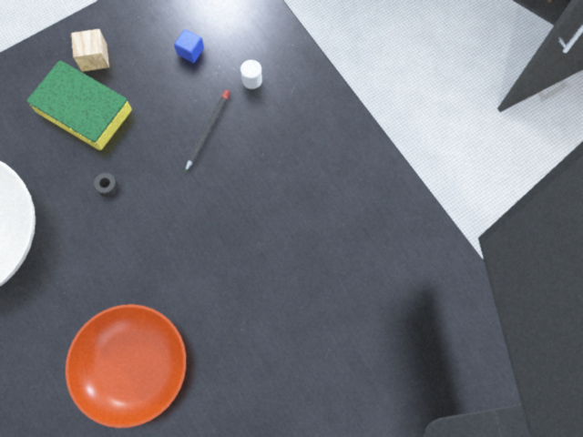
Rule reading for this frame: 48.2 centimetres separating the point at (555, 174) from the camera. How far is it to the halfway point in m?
0.241 meters
